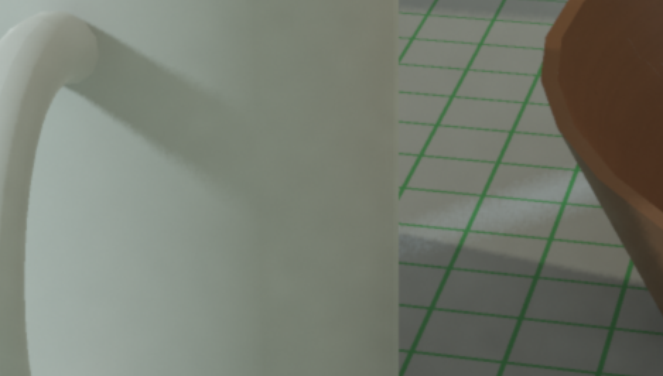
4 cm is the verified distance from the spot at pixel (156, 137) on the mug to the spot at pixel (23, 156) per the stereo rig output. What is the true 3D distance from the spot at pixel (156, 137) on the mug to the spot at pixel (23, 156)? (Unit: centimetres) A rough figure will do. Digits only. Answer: 4
